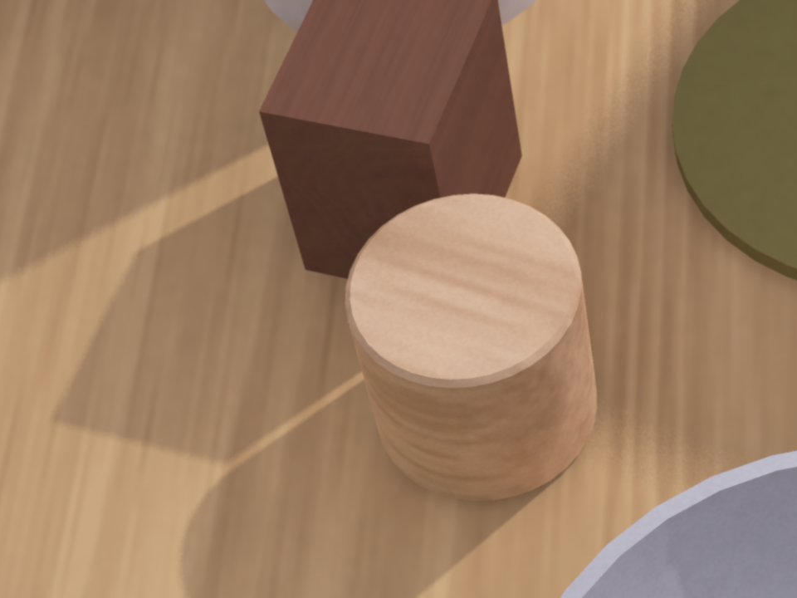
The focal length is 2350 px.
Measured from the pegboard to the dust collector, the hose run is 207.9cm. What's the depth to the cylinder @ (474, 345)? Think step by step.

Real size: about 4.1 cm
Edge pixels: (361, 370), (587, 325)
Size in pixels = sqrt((587 - 361)^2 + (370 - 325)^2) = 230 px
Distance from the camera = focal length * real size / size in pixels = 2350 * 4.1 / 230 = 41.9 cm
